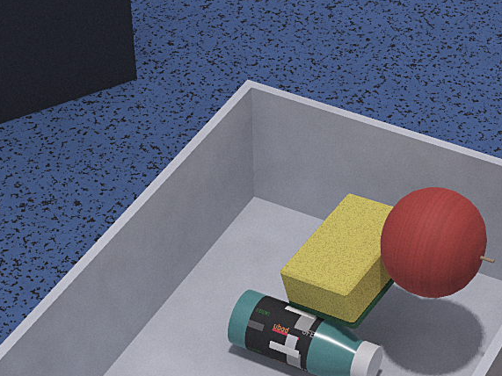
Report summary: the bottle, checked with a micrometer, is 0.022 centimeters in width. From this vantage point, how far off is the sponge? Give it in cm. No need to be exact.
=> 114 centimeters.
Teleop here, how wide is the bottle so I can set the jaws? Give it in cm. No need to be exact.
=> About 4 centimeters, going by the photo. Is 0.022 centimeters a typo?
